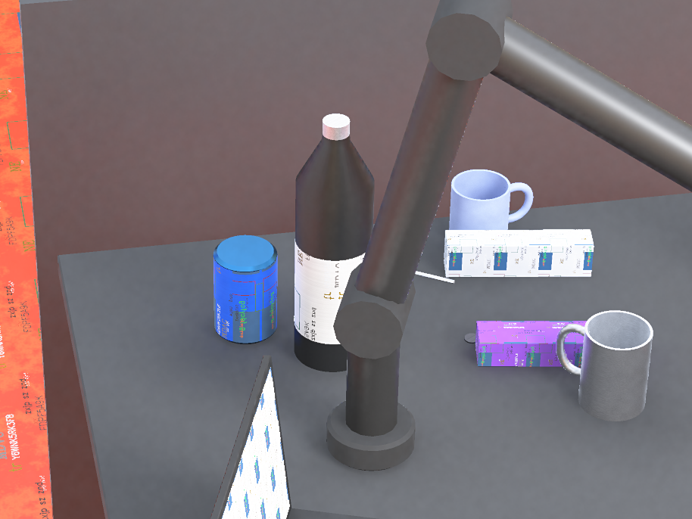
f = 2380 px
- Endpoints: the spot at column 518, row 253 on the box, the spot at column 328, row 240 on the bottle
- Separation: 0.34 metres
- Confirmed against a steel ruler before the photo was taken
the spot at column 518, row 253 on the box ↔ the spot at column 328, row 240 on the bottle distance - 0.34 metres.
